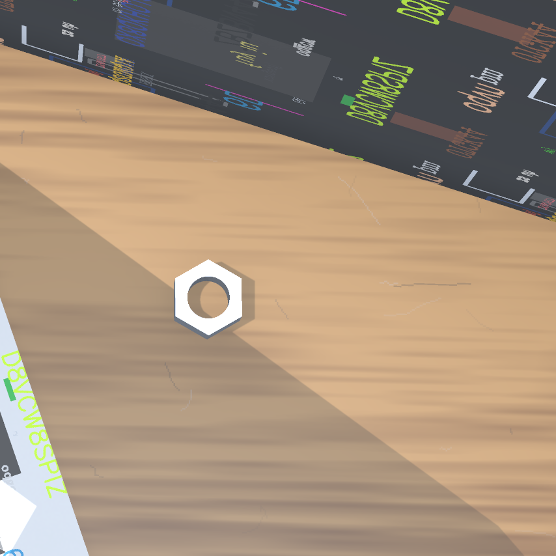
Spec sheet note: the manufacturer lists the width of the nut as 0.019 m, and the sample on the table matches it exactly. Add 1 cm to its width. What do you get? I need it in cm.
2.9 cm
